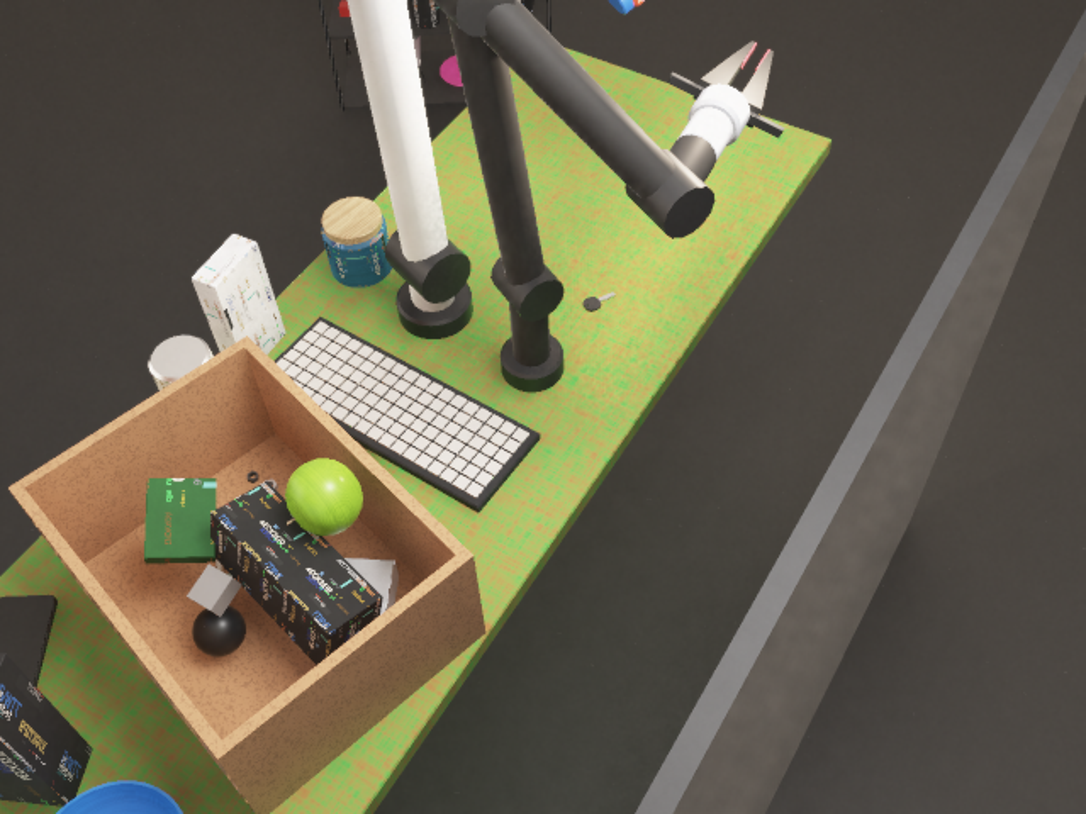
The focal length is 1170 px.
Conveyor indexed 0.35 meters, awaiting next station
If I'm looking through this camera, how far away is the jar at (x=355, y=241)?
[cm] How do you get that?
Real size ~ 11.8 cm
Opposite edges: (346, 199), (368, 285)
Size in the image = sqrt((368 - 346)**2 + (285 - 199)**2) = 89 px
Depth = focal length * real size / size in the image = 1170 * 11.8 / 89 = 155.1 cm
